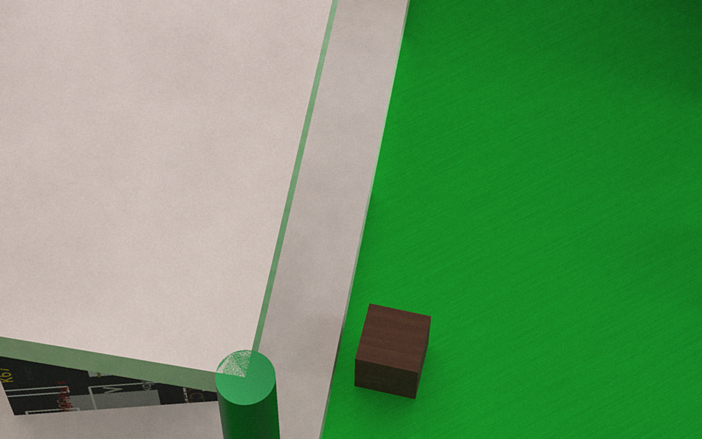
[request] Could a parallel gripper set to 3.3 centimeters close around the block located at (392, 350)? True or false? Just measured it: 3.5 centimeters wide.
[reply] False
